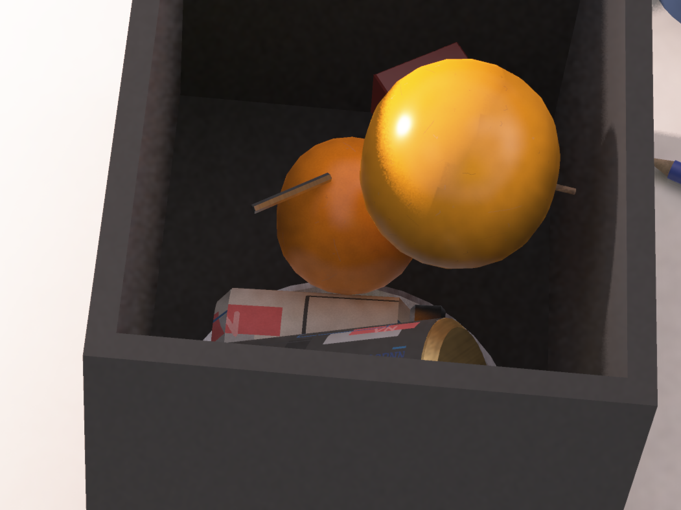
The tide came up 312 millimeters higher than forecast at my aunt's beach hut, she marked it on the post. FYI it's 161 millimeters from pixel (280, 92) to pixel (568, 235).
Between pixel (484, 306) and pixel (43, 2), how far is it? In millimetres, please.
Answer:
246 millimeters.
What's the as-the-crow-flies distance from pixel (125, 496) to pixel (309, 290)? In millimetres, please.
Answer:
184 millimeters.
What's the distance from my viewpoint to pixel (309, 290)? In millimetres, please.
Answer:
1029 millimeters.
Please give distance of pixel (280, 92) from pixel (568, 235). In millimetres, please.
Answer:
161 millimeters.
